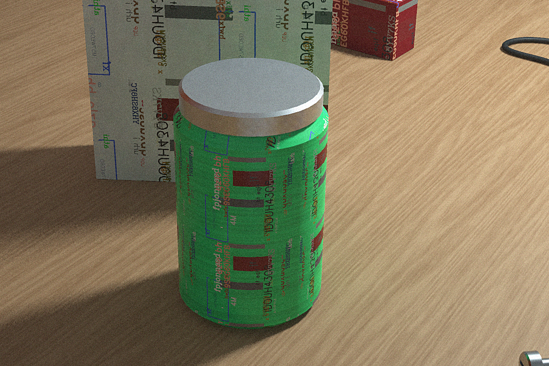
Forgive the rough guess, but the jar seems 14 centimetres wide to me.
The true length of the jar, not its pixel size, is 16.1 centimetres.
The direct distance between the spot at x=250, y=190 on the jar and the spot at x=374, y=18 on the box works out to 46.9 centimetres.
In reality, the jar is 8.6 centimetres wide.
